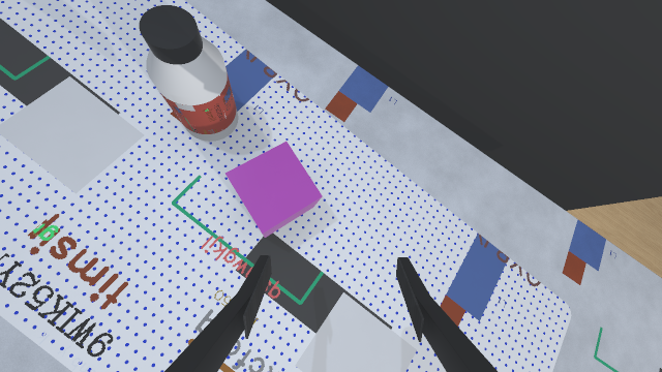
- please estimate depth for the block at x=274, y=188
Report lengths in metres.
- 0.198 meters
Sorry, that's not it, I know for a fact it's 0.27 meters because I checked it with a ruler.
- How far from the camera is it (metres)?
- 0.27 meters
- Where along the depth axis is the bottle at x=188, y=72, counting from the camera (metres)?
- 0.23 meters
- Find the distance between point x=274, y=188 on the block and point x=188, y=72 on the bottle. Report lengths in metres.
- 0.126 meters
